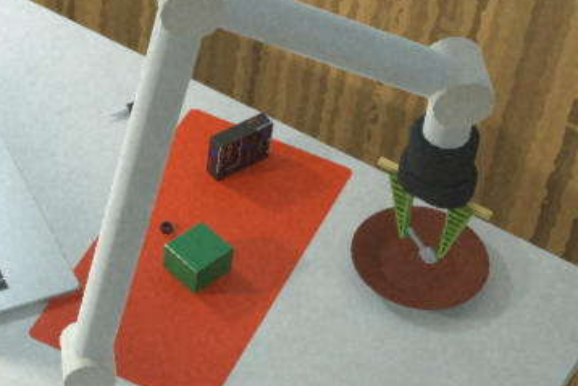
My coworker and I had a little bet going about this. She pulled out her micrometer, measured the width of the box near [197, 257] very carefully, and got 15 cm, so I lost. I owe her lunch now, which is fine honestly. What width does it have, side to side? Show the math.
Physical size ≈ 15.0 cm (given)
Answer: 15.0 cm
